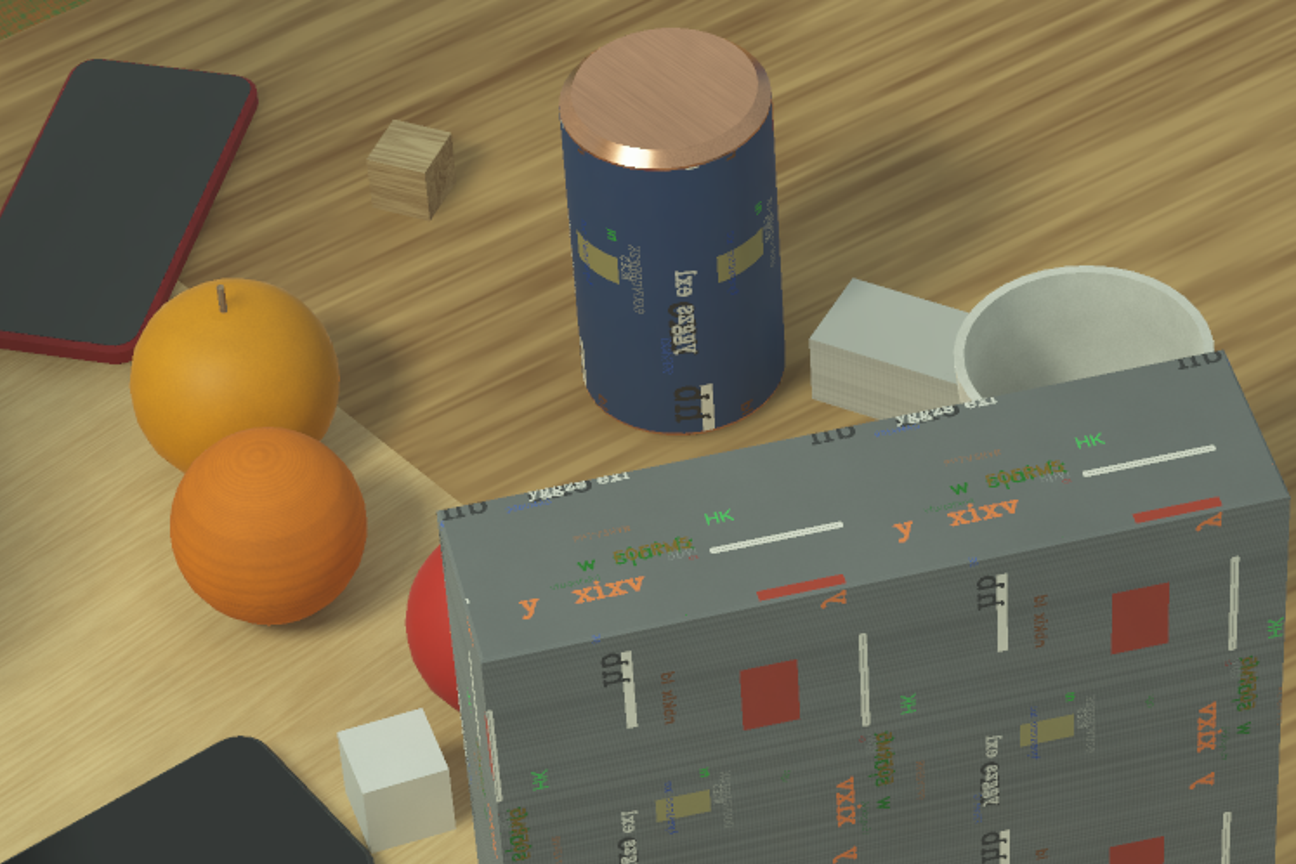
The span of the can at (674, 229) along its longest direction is 0.13 m.
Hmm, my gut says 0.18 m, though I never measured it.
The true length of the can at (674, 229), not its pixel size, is 0.13 m.
